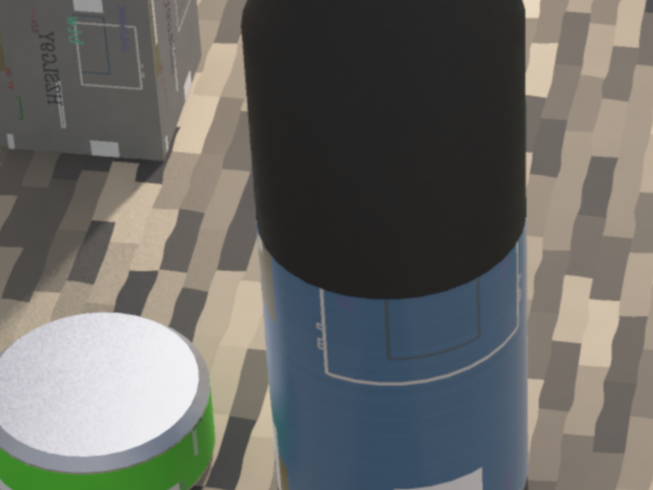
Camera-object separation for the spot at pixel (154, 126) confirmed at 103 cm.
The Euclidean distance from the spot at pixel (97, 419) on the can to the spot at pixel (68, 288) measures 10 cm.
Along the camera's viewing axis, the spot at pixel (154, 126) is 103 cm out.
